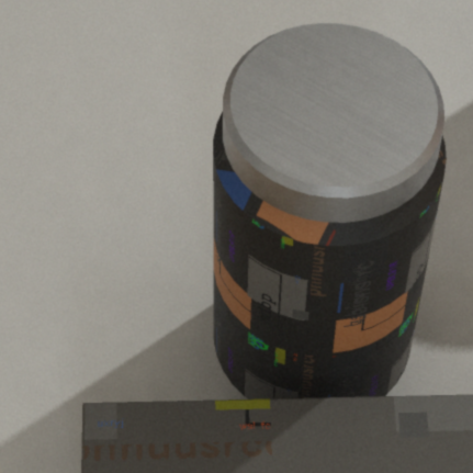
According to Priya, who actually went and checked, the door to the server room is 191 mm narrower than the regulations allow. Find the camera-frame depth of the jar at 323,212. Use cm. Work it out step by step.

True size ≈ 6.2 cm
Opposite edges: (213, 211), (437, 211)
Size in pixels = 437 − 213 = 224 px
Focal length ≈ 1690 px
Distance from the camera = focal length × true size / size in pixels = 1690 × 6.2 / 224 = 46.8 cm
